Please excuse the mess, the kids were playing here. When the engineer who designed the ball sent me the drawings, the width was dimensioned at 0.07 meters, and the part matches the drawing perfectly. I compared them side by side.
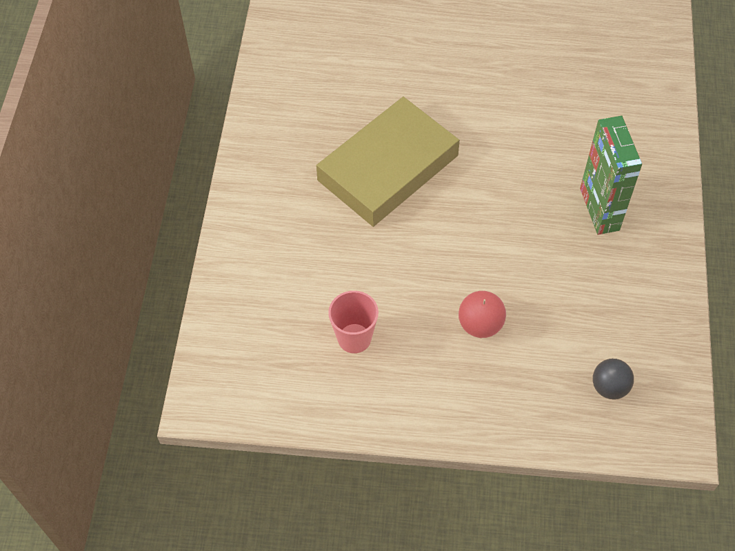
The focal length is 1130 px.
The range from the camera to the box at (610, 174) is 2.05 meters.
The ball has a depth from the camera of 1.97 meters.
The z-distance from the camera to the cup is 2.06 meters.
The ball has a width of 0.07 meters.
